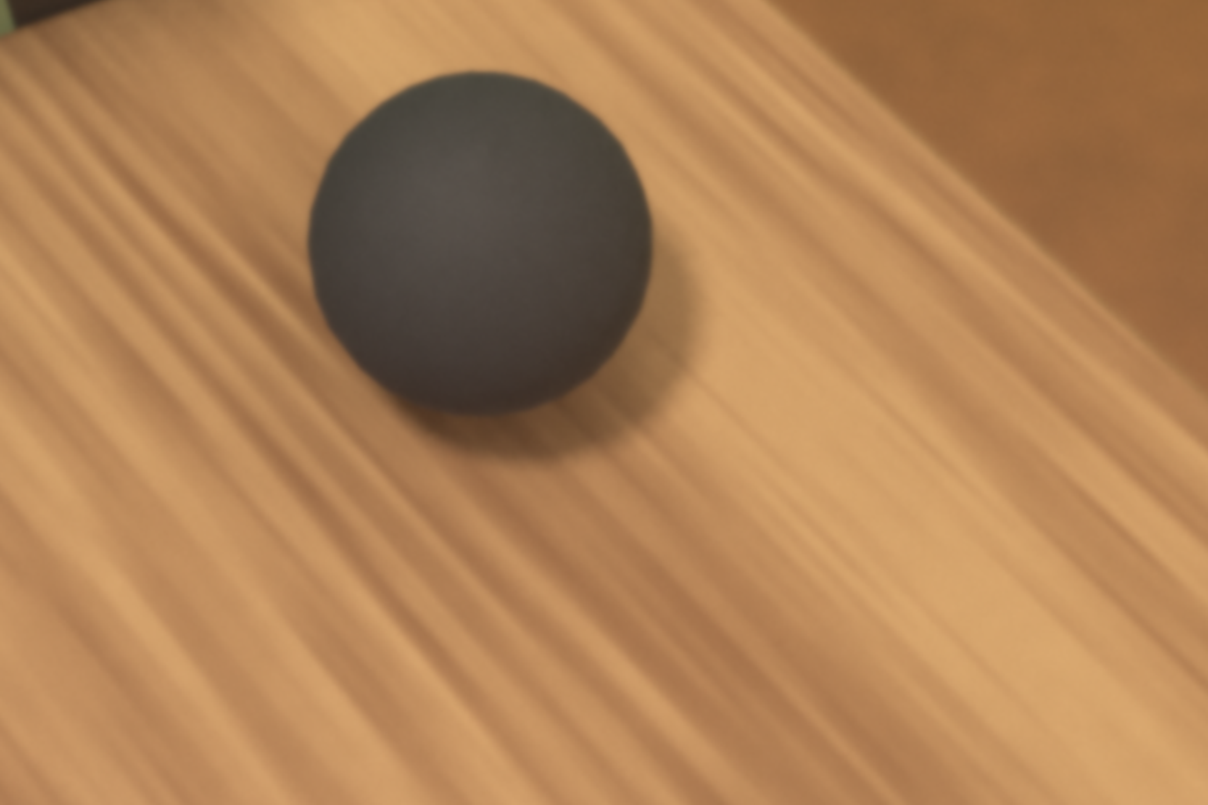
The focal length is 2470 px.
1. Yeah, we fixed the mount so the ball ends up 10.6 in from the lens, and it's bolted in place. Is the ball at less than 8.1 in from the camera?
No.
